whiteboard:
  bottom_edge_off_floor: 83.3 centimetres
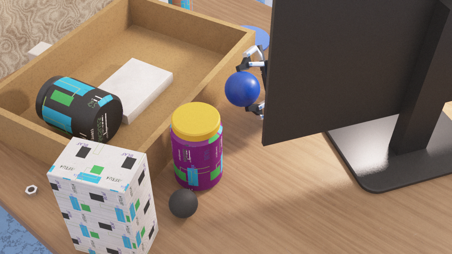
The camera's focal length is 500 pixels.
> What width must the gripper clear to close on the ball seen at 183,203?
~4.2 centimetres.
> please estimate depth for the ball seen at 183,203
~70.1 centimetres.
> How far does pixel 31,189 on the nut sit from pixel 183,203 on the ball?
~24.5 centimetres.
